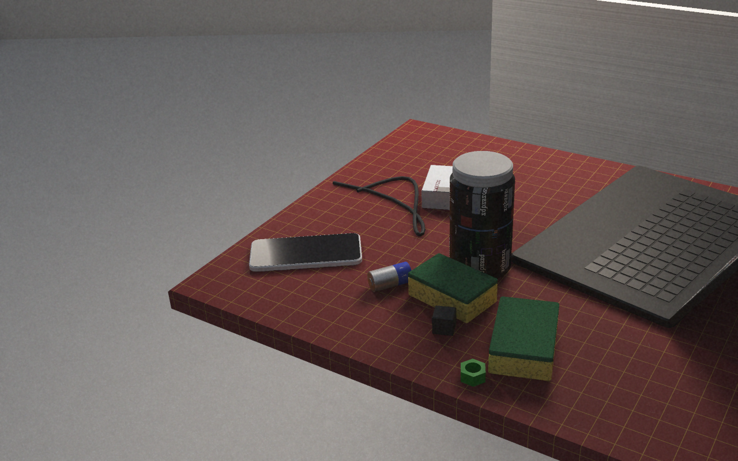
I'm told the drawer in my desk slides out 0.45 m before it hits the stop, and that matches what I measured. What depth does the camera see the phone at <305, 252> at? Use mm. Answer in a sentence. The distance between the lens and the phone at <305, 252> is 1125 mm.
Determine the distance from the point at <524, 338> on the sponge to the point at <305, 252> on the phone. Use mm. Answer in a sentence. The straight-line distance between the point at <524, 338> on the sponge and the point at <305, 252> on the phone is 336 mm.
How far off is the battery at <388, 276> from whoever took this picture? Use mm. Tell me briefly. The depth of the battery at <388, 276> is 1045 mm.
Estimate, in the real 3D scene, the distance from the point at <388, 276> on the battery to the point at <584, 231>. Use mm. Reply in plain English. Straight-line distance, the point at <388, 276> on the battery to the point at <584, 231>: 279 mm.
